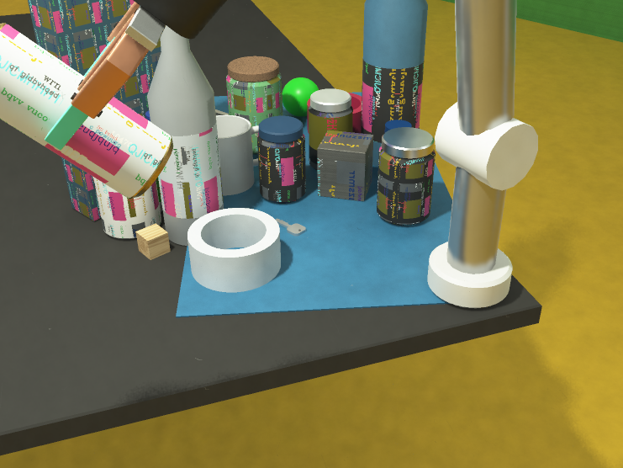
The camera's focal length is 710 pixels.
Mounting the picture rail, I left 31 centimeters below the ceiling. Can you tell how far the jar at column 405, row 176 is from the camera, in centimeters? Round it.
88 centimeters
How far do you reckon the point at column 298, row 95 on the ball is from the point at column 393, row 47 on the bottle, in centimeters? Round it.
26 centimeters
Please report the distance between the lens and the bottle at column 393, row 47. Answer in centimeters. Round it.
96 centimeters
